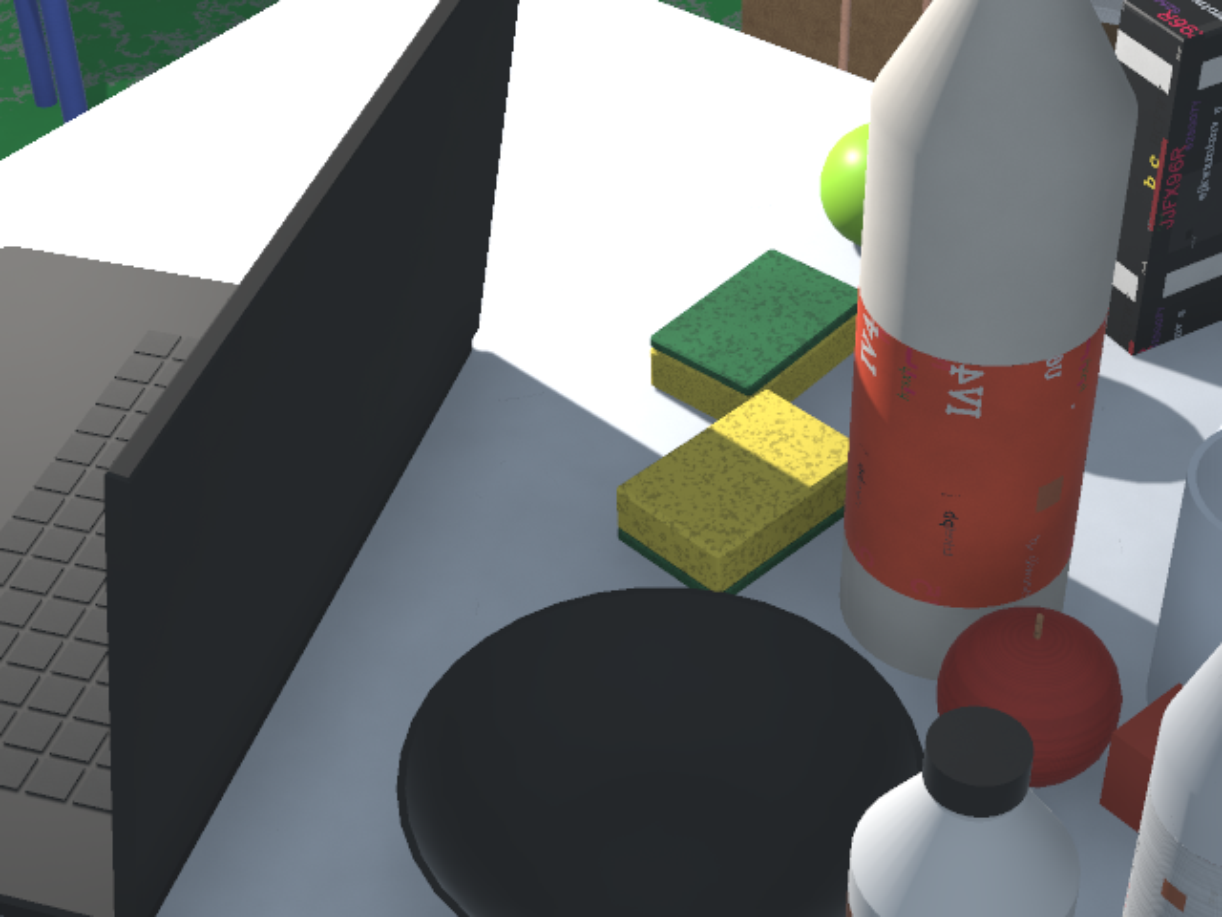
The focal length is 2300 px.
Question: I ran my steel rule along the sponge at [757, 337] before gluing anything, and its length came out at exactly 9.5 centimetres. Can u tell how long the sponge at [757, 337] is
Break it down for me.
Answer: Physical size = 9.5 cm (from the question)
There's nothing to calculate: the length is 9.5 cm.
